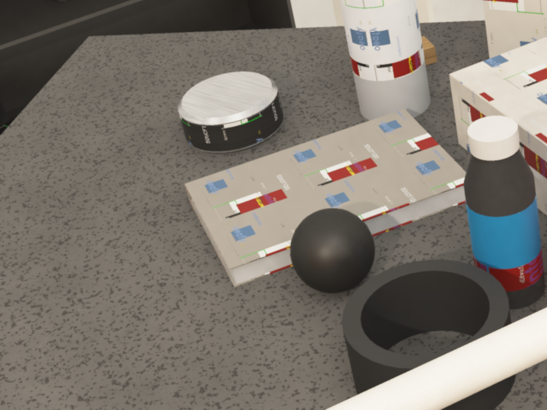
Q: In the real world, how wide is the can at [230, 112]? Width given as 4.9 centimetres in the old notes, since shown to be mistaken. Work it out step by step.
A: Depth: about 99.2 cm
Edge pixels: (182, 125), (280, 100)
Apparent size = sqrt((280 - 182)^2 + (125 - 100)^2) = 101 px
Focal length: about 1200 px
True size = depth * apparent size / focal length = 99.2 * 101 / 1200 = 8.3 cm
